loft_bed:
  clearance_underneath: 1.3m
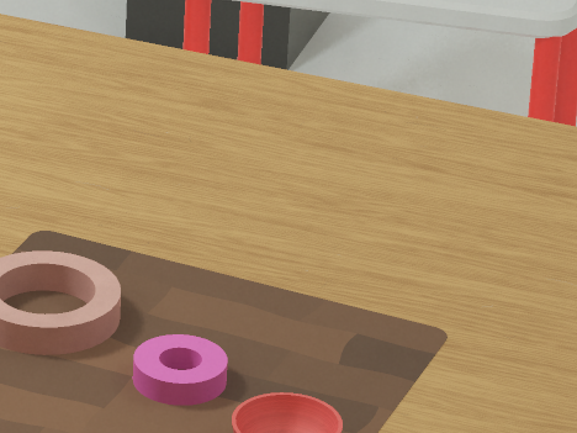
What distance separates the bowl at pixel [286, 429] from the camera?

about 2.97m

